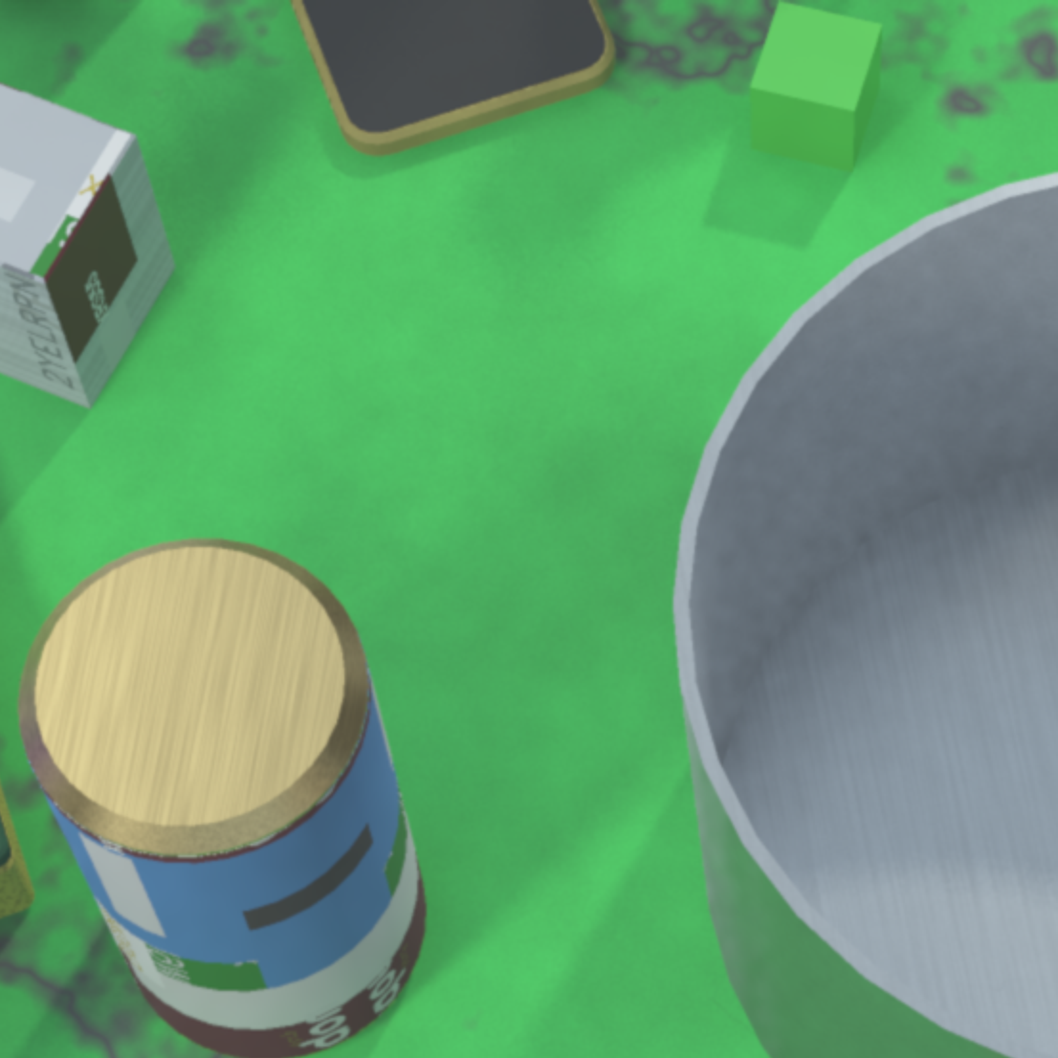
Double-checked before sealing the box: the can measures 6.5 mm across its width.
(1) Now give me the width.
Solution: It looks closer to 6.5 cm, so I'd double-check that 6.5 mm.
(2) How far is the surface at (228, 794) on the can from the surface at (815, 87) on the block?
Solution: Roughly 26.8 cm in a straight line.
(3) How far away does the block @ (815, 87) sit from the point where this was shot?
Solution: It's roughly 82.2 cm from the lens.
